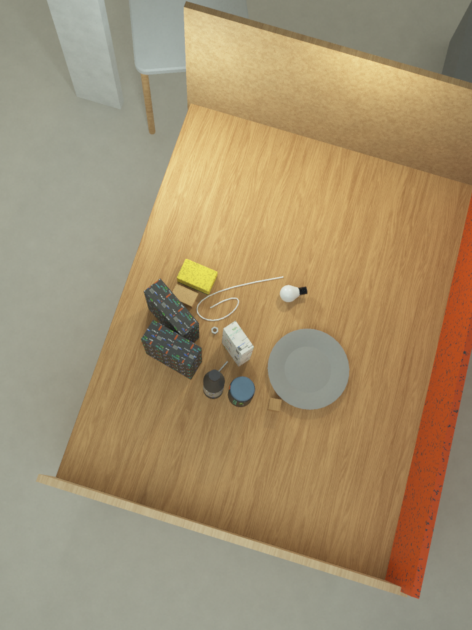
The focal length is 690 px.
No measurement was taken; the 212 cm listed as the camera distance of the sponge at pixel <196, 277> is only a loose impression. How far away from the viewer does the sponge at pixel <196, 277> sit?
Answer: 208 cm
